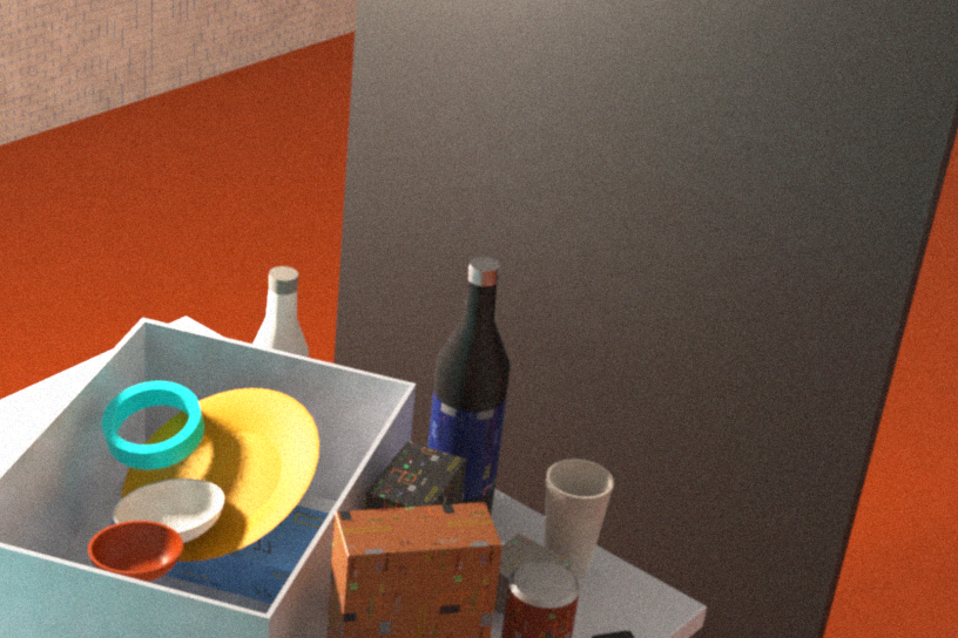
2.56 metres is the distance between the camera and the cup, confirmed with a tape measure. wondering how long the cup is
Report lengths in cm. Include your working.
Depth ≈ 256.0 cm (from the question)
Edges: (558, 552), (585, 460)
Apparent size = √((585 - 558)² + (552 - 460)²) = 96 px
Focal length ≈ 1820 px
True size = depth · apparent size / focal length = 256.0 · 96 / 1820 = 13.5 cm
